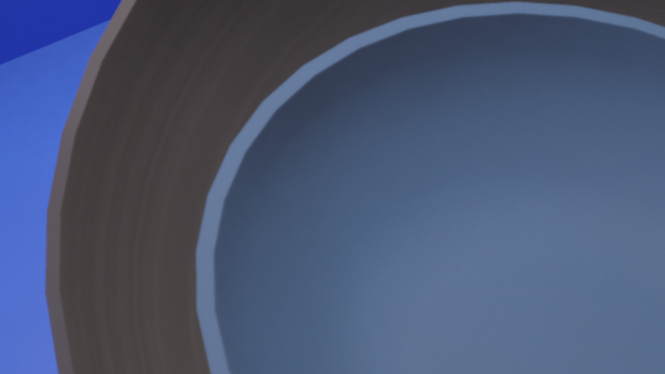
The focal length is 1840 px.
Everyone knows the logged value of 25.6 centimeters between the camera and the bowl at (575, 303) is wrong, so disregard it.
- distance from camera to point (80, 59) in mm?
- Close to 588 mm.
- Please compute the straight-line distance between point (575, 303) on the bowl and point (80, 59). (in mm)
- About 273 mm apart.
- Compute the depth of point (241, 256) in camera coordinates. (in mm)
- Somewhere near 327 mm.
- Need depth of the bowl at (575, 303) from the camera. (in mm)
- Depth: 354 mm.
